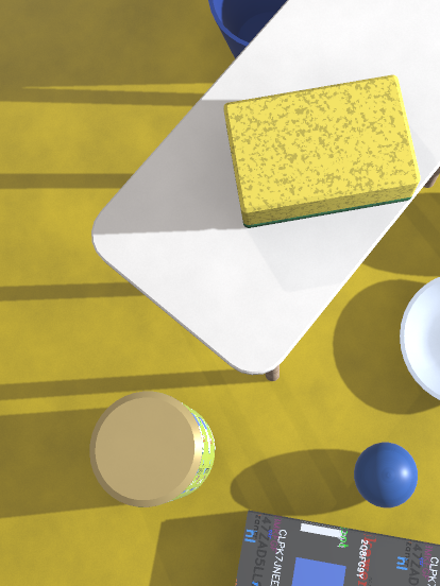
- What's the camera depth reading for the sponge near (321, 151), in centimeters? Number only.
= 48
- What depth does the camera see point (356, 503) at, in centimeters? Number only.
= 68.9
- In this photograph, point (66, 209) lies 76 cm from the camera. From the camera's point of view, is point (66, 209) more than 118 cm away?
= nope
